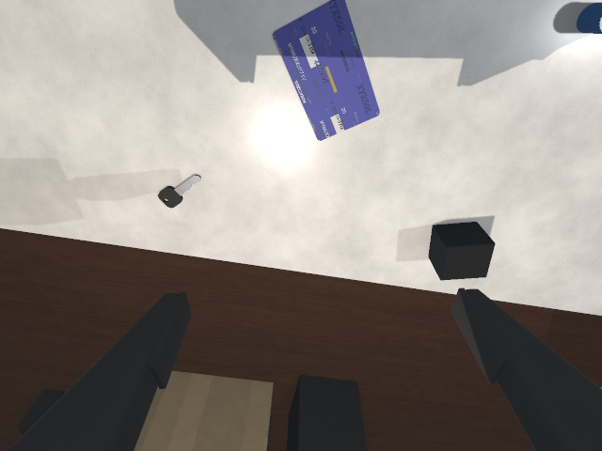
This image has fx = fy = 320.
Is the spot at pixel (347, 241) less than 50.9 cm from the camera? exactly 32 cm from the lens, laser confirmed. yes
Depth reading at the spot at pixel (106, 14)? Relative to the camera, the spot at pixel (106, 14) sits at a depth of 22 cm.
